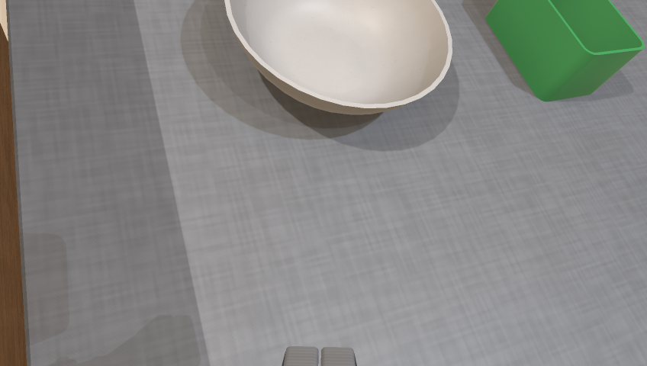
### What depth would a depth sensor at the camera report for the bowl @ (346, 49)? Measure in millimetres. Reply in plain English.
Somewhere near 347 mm.

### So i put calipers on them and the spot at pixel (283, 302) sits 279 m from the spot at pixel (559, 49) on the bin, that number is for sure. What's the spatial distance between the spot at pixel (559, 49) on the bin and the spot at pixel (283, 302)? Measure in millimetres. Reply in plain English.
279 m can't be right. It looks like about 279 mm.

